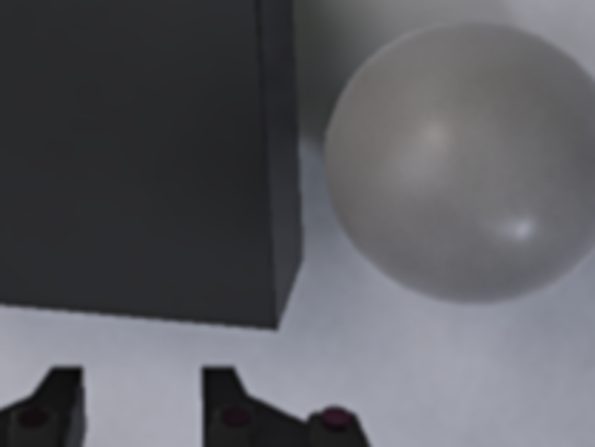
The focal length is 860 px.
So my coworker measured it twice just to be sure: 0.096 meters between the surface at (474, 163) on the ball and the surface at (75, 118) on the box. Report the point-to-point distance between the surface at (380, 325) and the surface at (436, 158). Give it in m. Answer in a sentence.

Taking depth into account, the surface at (380, 325) and the surface at (436, 158) are 0.101 meters apart.

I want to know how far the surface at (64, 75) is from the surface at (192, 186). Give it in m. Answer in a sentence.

Going straight from the surface at (64, 75) to the surface at (192, 186) covers 0.041 meters.

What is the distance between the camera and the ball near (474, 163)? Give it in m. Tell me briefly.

The ball near (474, 163) is at a depth of 0.172 meters.

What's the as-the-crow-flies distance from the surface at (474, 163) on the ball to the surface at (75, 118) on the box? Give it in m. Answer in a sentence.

The segment joining the surface at (474, 163) on the ball and the surface at (75, 118) on the box has a length of 0.096 meters.

